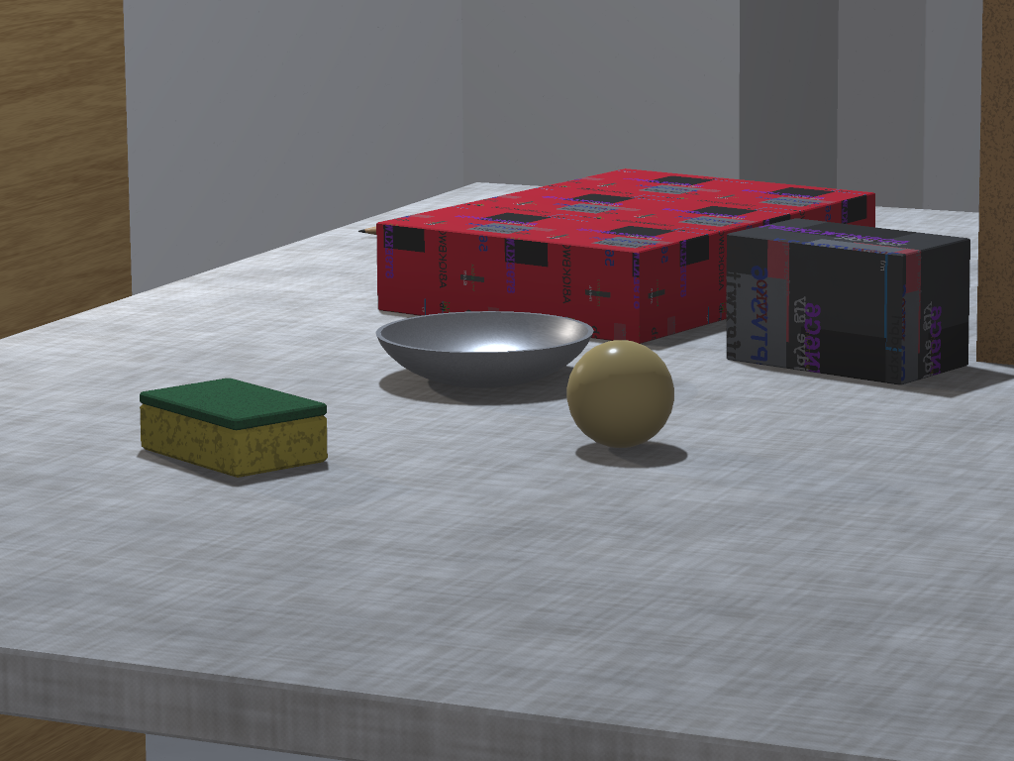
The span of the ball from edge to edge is 0.06 m.
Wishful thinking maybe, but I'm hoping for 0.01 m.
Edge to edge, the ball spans 0.06 m.
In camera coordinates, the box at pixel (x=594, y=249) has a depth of 2.19 m.
